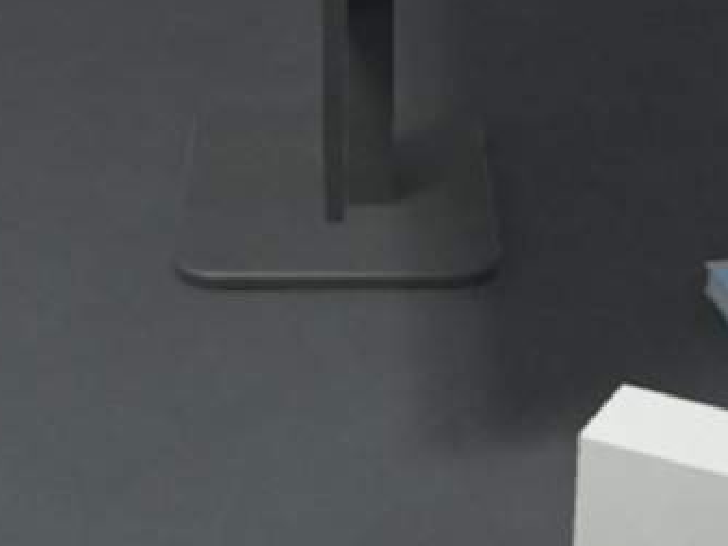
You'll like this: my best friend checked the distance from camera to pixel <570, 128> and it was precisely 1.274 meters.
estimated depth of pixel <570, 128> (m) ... 1.274
